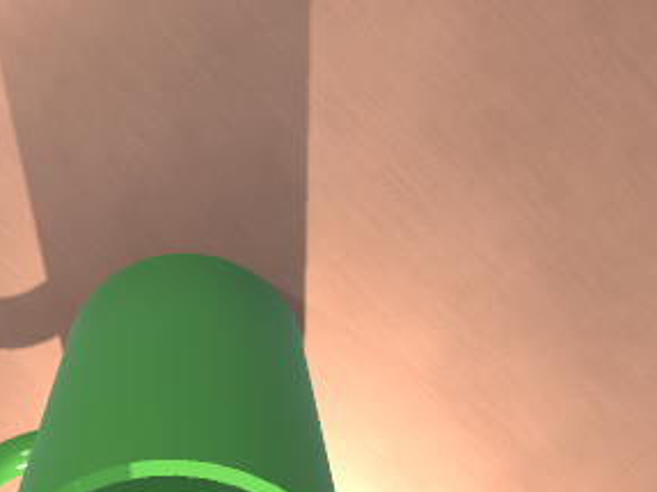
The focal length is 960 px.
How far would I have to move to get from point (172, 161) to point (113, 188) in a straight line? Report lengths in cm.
1.7 centimetres
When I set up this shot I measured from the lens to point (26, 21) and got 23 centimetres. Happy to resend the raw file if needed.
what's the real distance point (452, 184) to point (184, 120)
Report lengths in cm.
7.1 centimetres
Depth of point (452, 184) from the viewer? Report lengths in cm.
25.6 centimetres
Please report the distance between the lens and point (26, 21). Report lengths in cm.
23 centimetres
